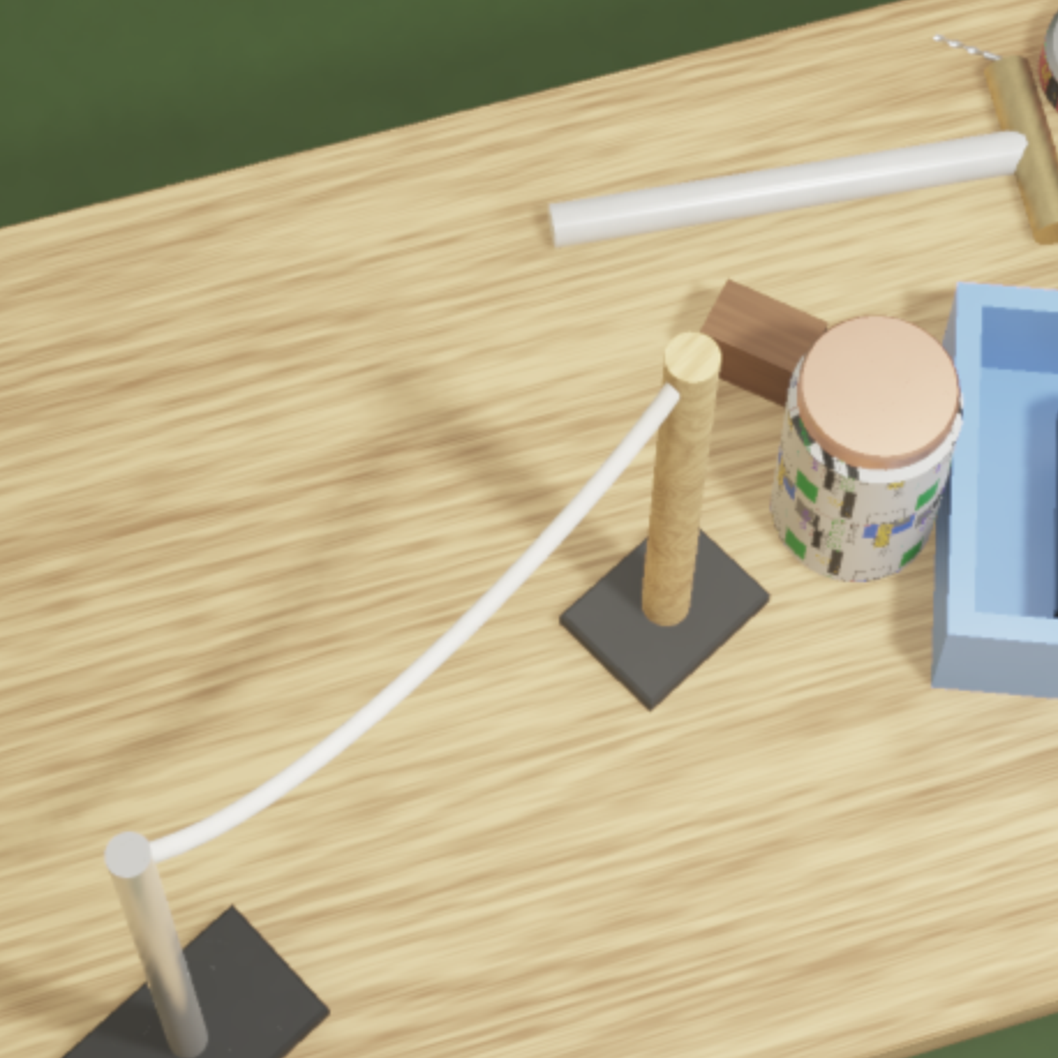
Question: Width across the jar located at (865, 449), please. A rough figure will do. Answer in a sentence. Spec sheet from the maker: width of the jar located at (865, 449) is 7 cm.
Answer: It's 7 cm.

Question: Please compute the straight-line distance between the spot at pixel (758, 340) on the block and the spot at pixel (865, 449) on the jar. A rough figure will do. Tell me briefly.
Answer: Straight line: 14 cm.

